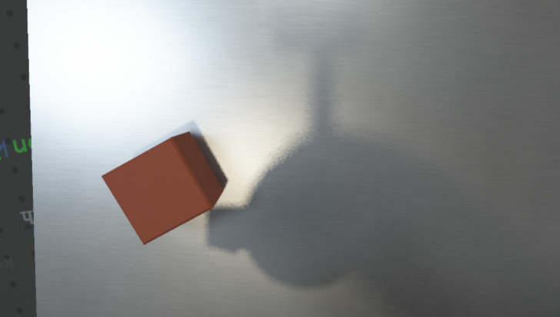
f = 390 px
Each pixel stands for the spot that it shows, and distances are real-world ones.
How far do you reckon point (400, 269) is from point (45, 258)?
0.24 m
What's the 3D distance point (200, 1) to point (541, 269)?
0.285 m
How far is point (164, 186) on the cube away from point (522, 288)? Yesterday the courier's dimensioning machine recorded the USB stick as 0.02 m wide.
0.245 m
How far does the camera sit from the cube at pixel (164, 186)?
0.208 m
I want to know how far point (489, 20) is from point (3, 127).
0.314 m
